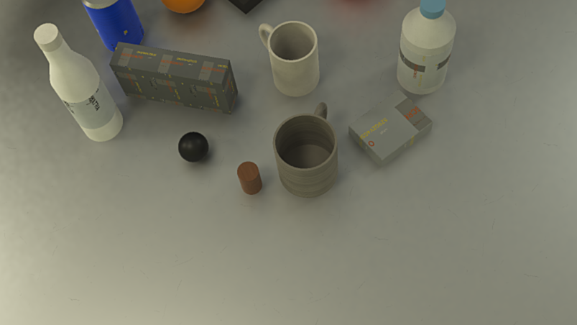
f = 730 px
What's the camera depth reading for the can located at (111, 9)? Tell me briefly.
The depth is 101 cm.
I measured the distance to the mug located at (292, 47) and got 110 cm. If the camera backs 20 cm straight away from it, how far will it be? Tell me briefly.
It works out to 130 cm.
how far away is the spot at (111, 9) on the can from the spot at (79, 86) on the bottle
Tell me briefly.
I get 16 cm.
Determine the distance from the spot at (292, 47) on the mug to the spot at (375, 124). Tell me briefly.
It comes to 18 cm.
